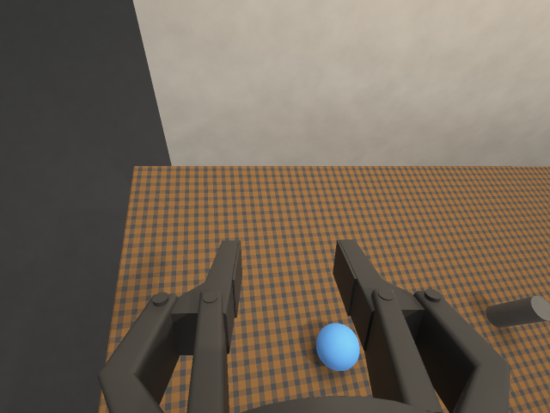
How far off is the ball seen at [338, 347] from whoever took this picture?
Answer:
251 mm
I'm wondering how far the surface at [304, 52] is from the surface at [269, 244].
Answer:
411 mm
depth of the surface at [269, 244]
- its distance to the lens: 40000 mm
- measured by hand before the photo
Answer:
Roughly 336 mm. The 40000 mm figure must have the wrong number or unit.
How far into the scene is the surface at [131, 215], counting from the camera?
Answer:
323 mm
